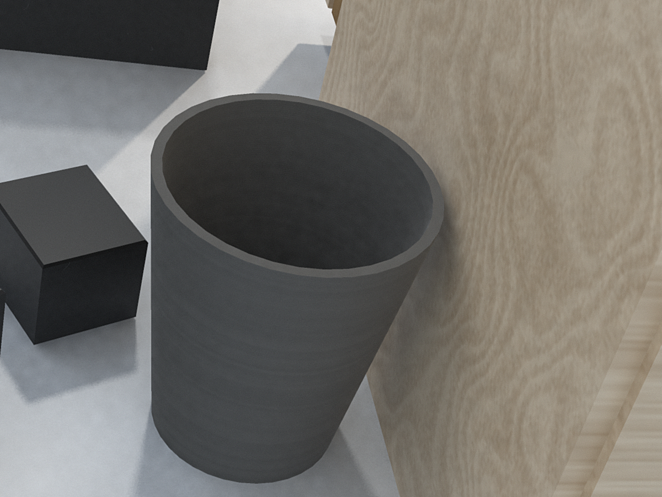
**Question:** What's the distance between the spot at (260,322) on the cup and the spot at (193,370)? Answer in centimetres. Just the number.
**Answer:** 3.3

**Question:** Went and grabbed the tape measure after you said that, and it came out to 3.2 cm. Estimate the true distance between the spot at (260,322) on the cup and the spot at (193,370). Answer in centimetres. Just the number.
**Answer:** 3.2

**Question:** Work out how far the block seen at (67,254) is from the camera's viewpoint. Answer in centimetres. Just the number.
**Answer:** 42.4

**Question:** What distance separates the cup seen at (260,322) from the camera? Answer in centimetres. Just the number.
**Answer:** 36.5

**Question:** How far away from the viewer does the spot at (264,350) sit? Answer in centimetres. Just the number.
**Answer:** 37.2

